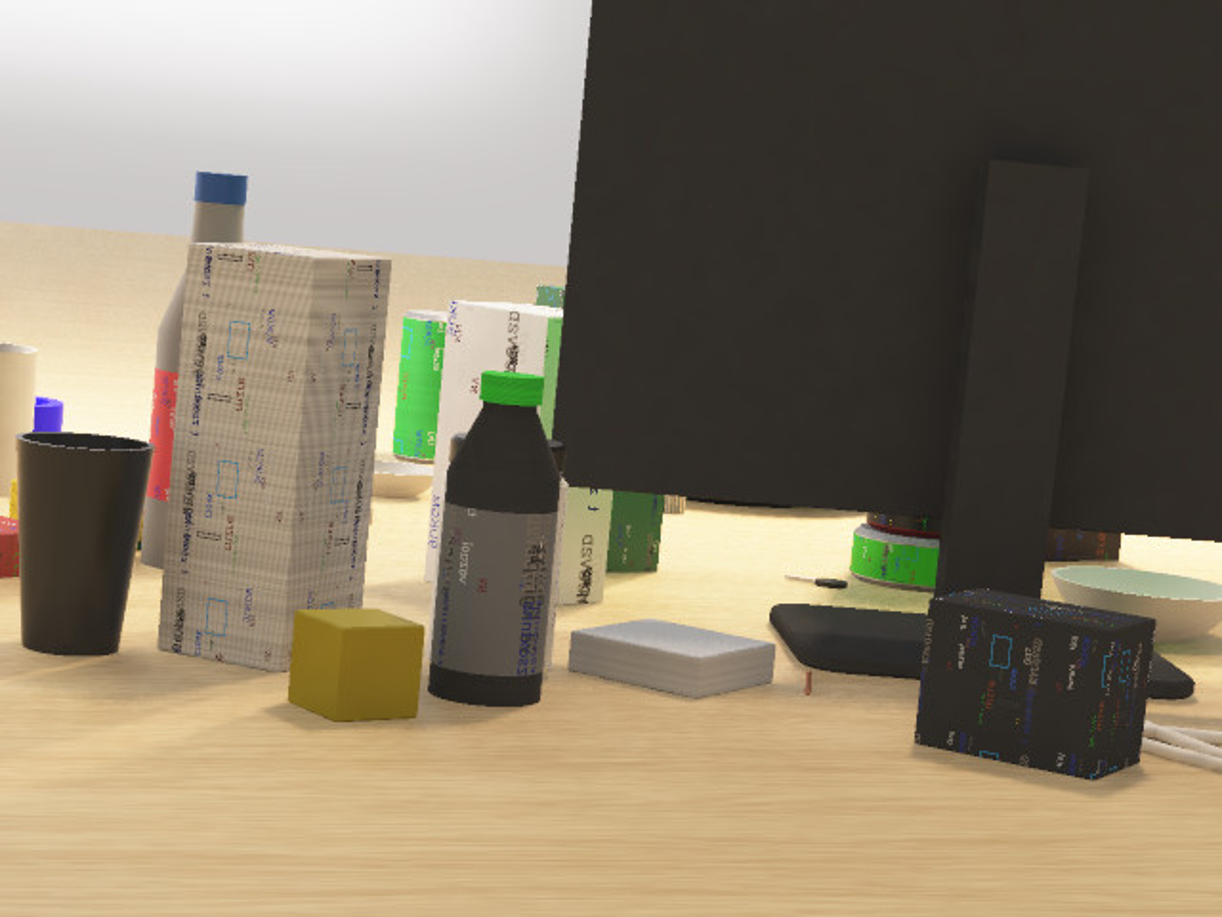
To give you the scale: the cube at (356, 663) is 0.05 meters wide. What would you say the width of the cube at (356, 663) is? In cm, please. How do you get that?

True size = 5.0 cm (given)
There's nothing to calculate: the width is 5.0 cm.
